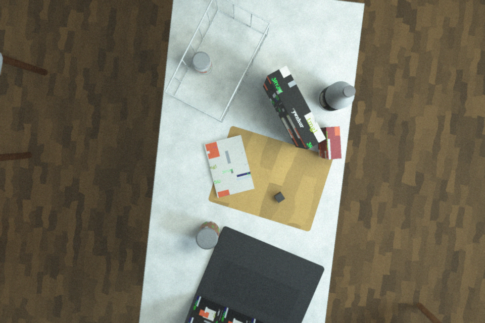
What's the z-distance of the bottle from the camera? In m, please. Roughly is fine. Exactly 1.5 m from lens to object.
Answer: 1.5
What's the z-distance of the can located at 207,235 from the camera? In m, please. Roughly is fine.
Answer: 1.6
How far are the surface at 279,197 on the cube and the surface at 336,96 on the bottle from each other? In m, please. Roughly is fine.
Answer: 0.4
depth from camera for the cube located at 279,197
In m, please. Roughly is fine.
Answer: 1.7
